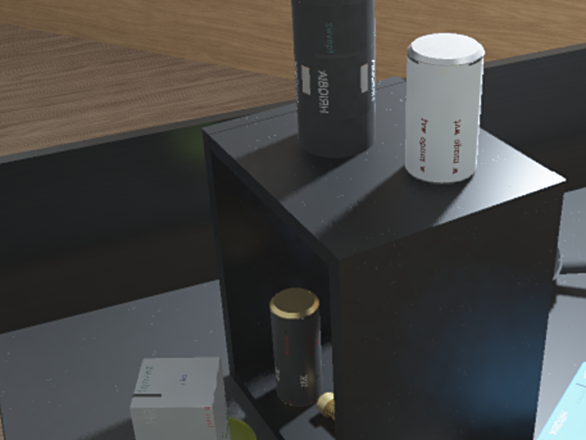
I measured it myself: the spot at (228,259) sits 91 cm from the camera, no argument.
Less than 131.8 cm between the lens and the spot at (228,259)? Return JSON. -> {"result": true}
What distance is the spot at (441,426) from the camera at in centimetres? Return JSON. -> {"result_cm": 80.9}
